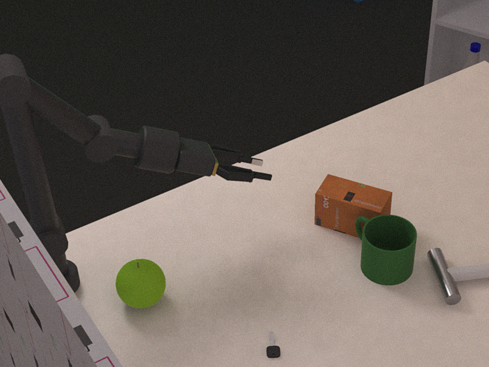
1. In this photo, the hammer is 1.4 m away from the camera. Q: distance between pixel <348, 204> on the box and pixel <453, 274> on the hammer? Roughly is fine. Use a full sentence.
The vector from pixel <348, 204> on the box to pixel <453, 274> on the hammer has a length of 0.2 m.
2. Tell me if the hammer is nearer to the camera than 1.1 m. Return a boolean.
false
